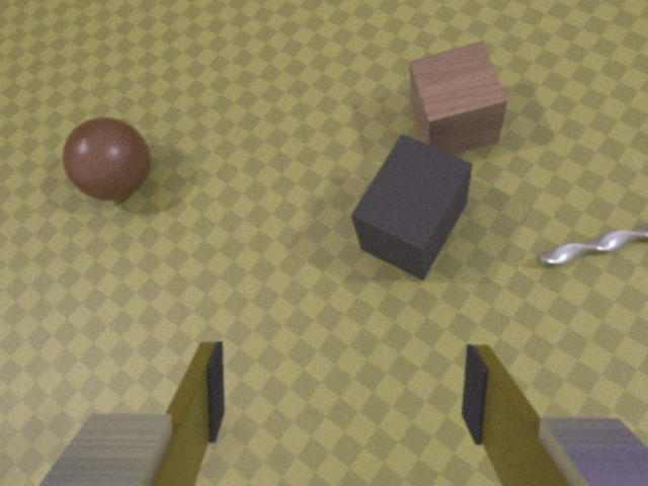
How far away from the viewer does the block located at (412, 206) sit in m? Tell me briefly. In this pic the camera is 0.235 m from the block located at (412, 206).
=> 0.235 m, going by the figure you gave.
